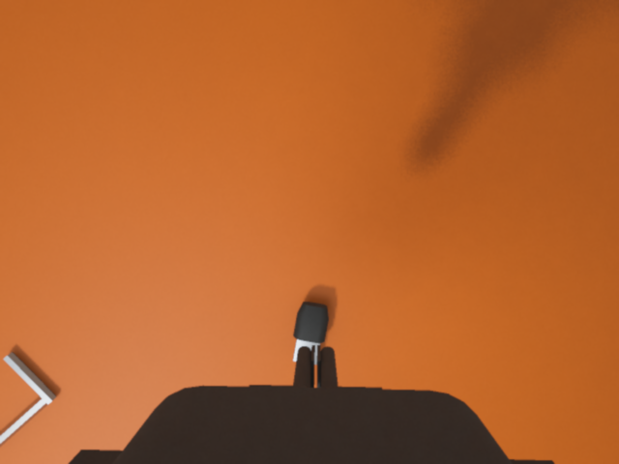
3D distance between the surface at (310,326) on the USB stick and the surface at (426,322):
6 centimetres
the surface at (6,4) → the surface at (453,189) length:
23.3 centimetres
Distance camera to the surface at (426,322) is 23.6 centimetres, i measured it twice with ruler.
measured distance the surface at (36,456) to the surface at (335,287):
18 centimetres
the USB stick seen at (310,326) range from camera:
22.5 centimetres
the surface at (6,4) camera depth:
21.9 centimetres
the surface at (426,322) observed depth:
23.6 centimetres
